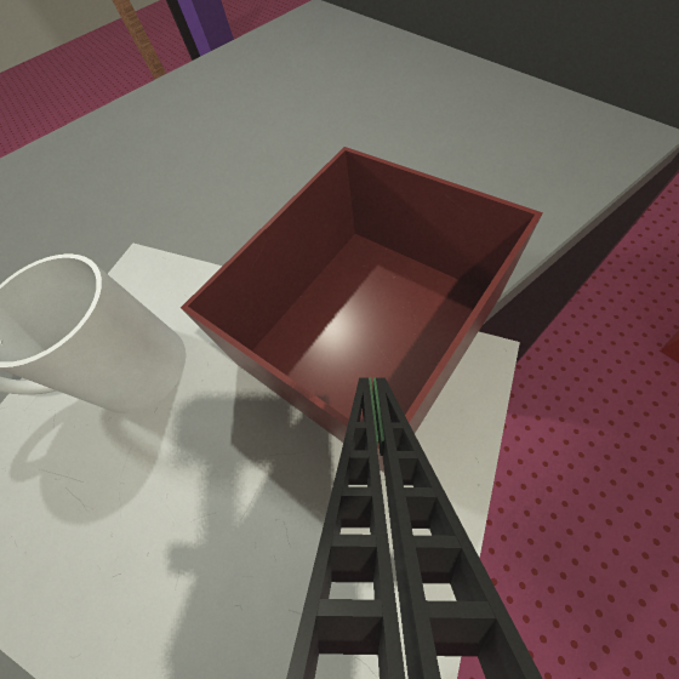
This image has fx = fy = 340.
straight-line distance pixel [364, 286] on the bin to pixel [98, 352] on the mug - 190 mm
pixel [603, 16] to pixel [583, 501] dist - 1097 mm
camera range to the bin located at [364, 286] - 281 mm
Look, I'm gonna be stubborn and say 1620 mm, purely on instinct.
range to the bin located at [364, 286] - 281 mm
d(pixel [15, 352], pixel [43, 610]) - 159 mm
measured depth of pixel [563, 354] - 1162 mm
